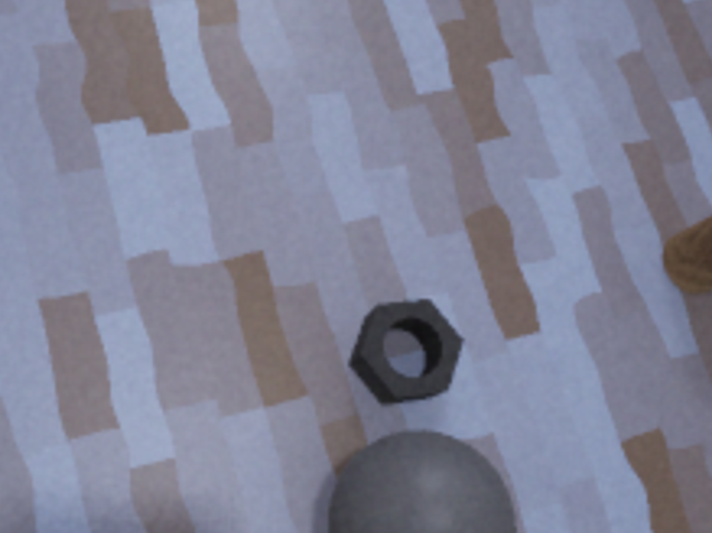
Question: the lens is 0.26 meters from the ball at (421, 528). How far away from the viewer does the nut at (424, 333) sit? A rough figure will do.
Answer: 0.35 meters

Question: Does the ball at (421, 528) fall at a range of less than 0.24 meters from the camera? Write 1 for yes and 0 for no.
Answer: 0

